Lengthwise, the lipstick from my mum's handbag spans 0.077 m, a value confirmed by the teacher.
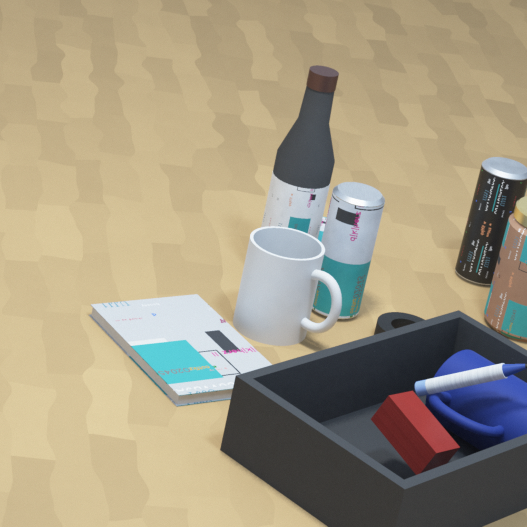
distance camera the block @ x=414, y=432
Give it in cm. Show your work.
Actual size ≈ 7.4 cm
Endpoints: (386, 399), (441, 465)
Size in the image = √((441 - 386)² + (465 - 399)²) = 86 px
Focal length ≈ 1990 px
Depth = focal length · actual size / size in the image = 1990 · 7.4 / 86 = 171.2 cm
